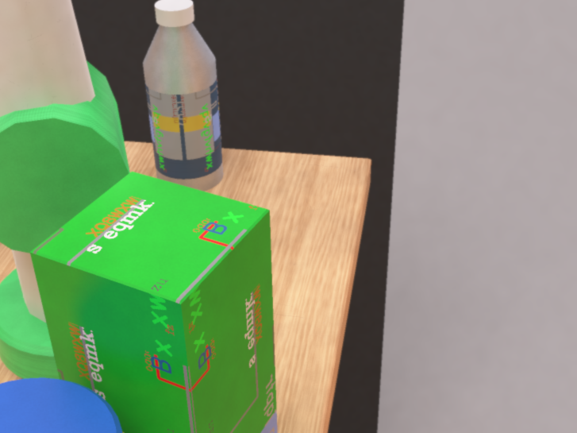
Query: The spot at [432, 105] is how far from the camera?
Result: 2.769 m
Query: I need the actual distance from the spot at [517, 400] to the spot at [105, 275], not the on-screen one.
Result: 1.527 m
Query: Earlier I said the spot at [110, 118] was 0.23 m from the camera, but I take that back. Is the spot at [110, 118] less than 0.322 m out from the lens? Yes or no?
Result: no
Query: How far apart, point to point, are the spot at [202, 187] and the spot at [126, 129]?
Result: 0.472 m
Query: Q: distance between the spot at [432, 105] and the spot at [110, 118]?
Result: 2.361 m
